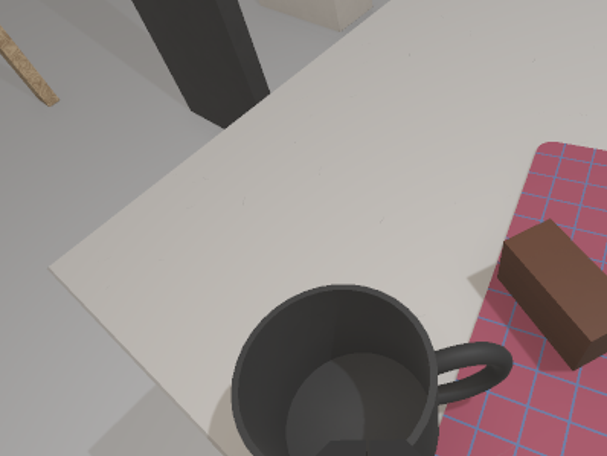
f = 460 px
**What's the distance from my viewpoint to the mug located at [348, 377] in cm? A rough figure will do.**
26 cm.

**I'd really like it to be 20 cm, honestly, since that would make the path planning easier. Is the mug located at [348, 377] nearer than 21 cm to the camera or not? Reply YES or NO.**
NO.

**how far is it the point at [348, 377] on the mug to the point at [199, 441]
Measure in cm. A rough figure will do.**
112 cm.

